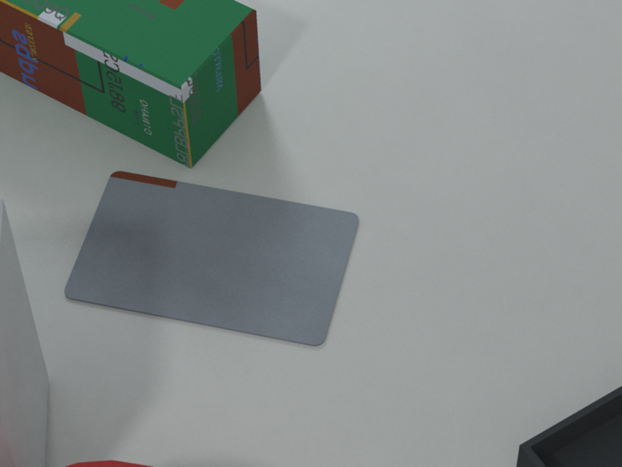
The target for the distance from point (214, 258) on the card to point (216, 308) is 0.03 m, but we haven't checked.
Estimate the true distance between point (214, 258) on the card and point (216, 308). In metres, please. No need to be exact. 0.02
